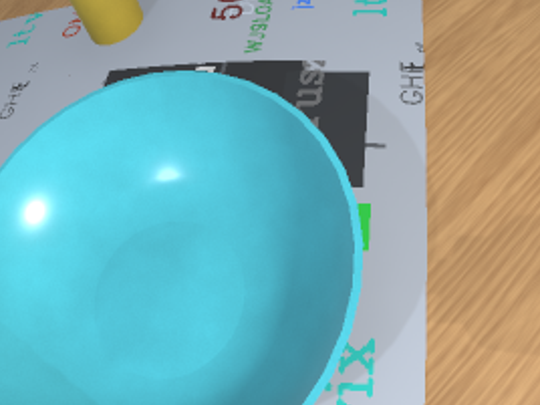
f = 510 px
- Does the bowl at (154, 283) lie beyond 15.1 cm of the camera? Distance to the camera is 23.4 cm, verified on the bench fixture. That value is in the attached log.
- Yes.
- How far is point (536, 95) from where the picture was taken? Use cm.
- 25.4 cm from the camera.
